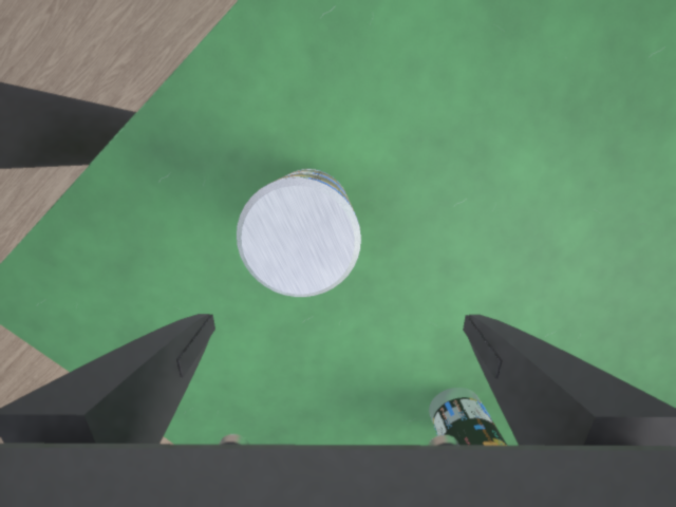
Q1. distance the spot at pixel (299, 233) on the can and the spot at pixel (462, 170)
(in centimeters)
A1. Roughly 18 cm

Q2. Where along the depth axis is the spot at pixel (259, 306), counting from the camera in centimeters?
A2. Roughly 30.5 cm

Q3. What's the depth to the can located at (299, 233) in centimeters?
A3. Roughly 16.8 cm

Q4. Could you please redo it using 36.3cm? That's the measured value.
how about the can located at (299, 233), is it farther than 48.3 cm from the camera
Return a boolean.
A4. False

